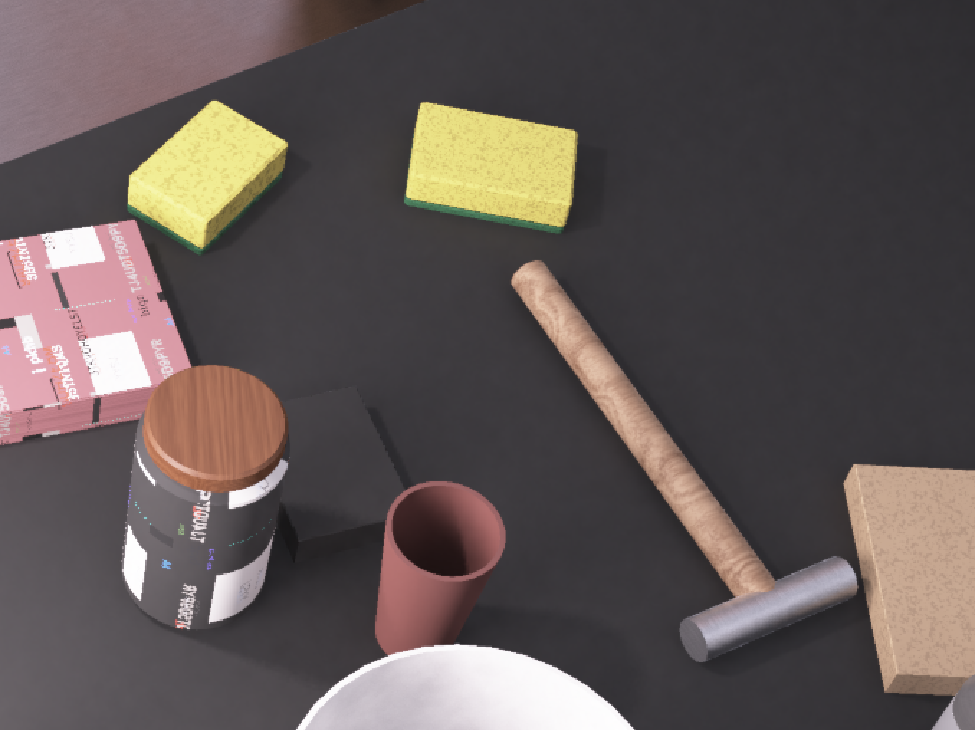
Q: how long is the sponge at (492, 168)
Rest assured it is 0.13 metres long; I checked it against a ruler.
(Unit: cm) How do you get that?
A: Real size = 13.0 cm (from the question)
So the length is 13.0 cm.
